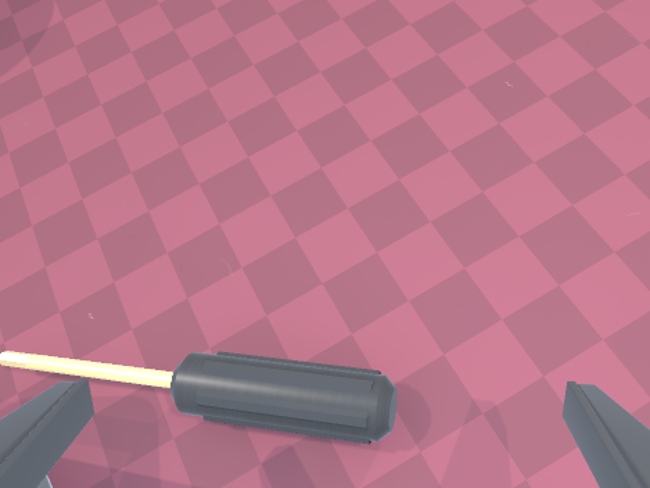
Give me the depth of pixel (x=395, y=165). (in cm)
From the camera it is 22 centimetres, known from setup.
22 cm
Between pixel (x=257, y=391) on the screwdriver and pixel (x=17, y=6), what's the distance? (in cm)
approximately 25.6 cm
